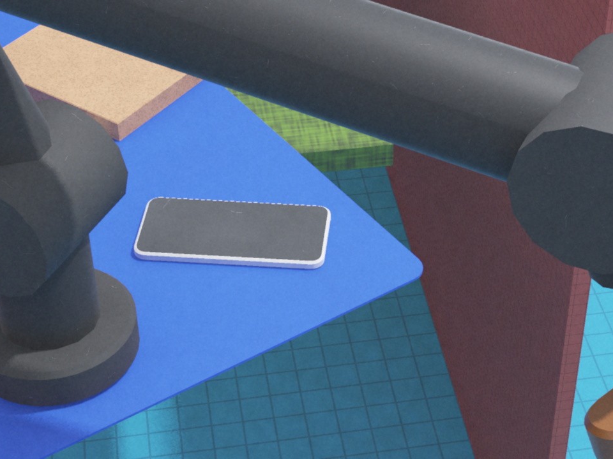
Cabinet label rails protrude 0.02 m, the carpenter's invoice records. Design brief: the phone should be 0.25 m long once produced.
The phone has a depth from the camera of 1.2 m.
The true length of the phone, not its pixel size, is 0.16 m.
